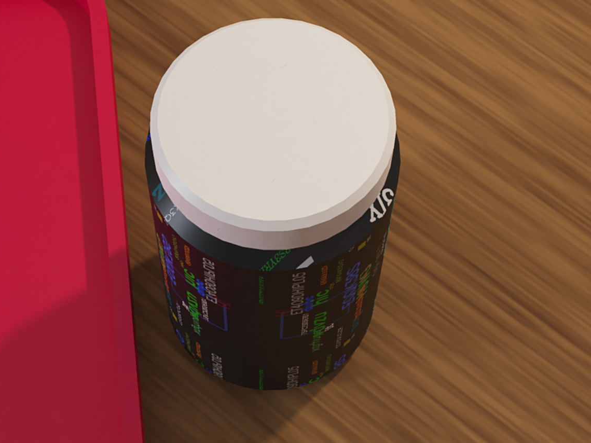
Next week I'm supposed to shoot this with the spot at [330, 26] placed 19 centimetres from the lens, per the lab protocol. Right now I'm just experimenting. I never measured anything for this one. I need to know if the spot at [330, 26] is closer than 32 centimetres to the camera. No
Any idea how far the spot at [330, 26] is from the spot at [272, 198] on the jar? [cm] 18
